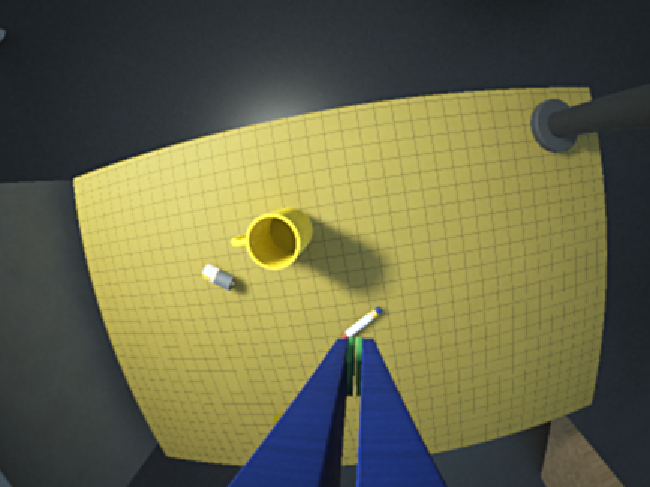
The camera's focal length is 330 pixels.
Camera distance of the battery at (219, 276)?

About 0.517 metres.

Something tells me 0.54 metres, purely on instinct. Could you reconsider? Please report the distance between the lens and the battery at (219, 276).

About 0.517 metres.

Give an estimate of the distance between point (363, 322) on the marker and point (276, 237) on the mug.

It's about 0.191 metres.

